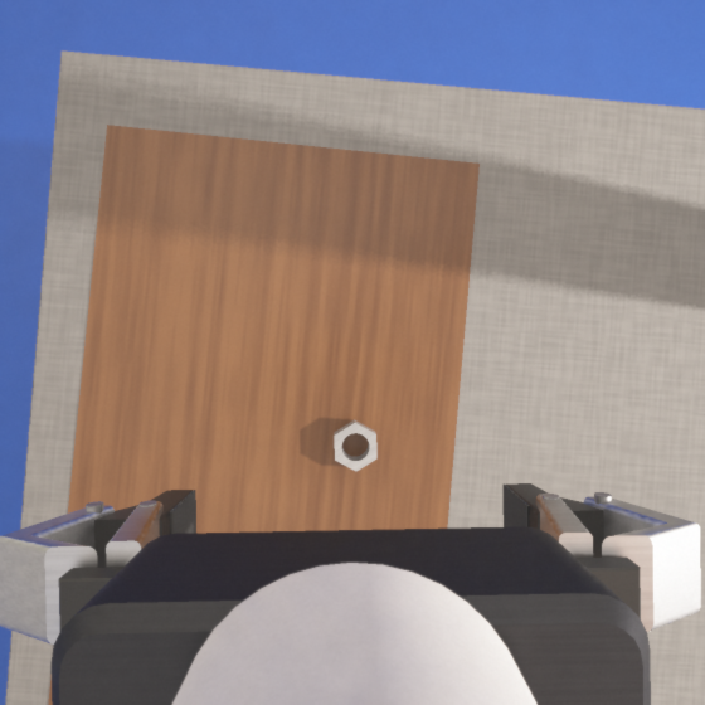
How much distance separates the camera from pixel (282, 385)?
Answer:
305 millimeters
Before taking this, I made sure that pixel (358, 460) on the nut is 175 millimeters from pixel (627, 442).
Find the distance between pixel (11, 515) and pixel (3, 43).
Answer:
943 millimeters
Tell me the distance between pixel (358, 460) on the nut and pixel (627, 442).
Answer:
175 millimeters
